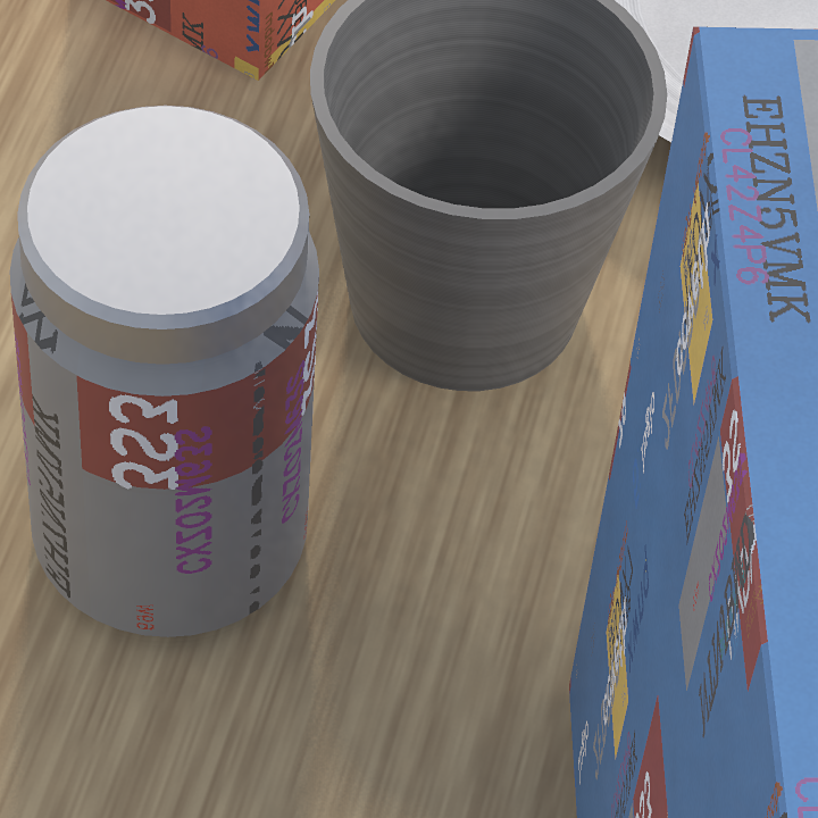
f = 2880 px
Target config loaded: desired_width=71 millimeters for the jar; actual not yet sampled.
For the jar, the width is 60 millimeters.
